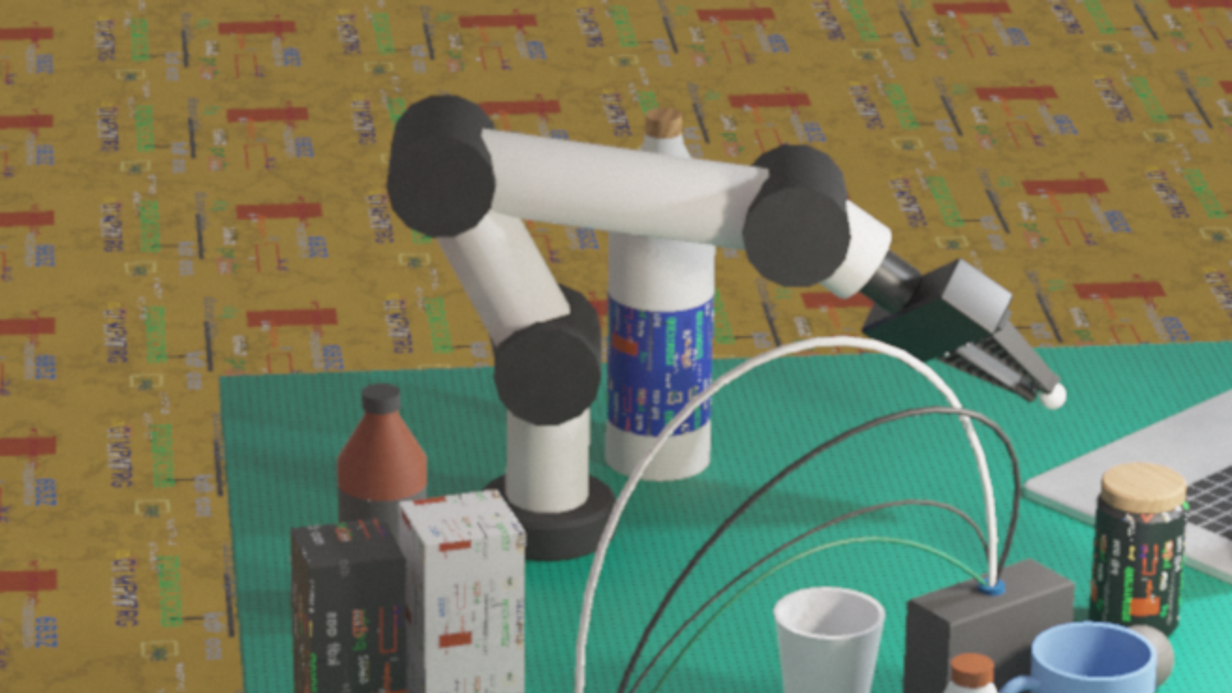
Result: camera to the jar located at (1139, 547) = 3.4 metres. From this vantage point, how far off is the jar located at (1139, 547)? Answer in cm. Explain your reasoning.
Depth ≈ 340.0 cm (given)
There's nothing to calculate: the depth is 340.0 cm.
